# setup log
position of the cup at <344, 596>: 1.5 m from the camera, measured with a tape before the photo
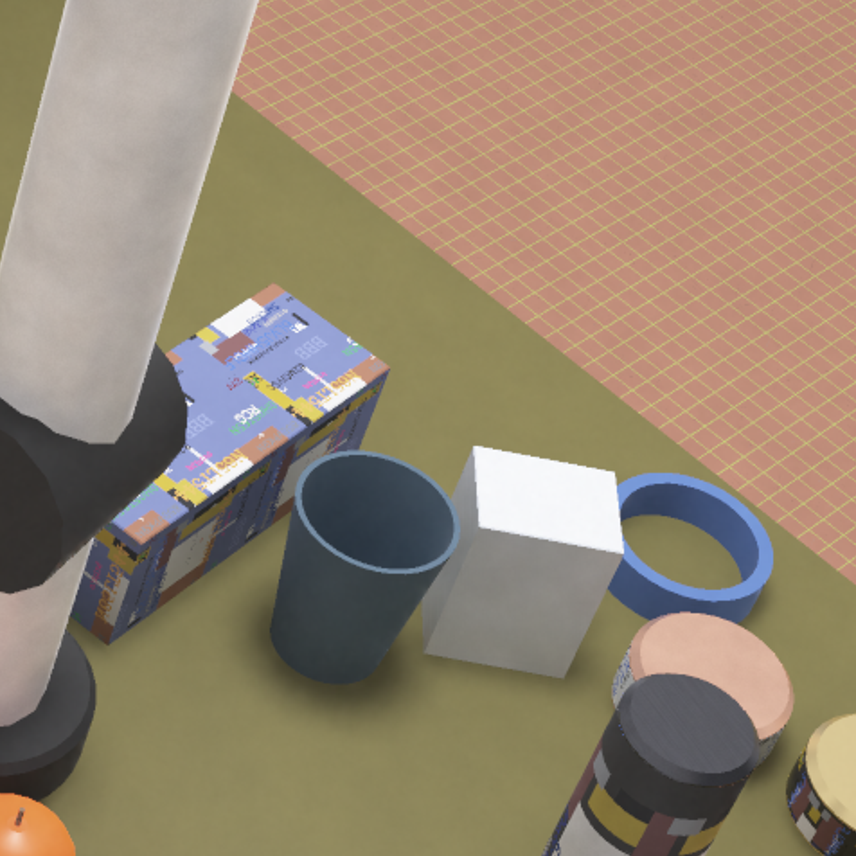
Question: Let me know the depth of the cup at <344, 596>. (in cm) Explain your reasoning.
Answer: Depth = 150.0 cm (as stated)
There's nothing to calculate: the depth is 150.0 cm.
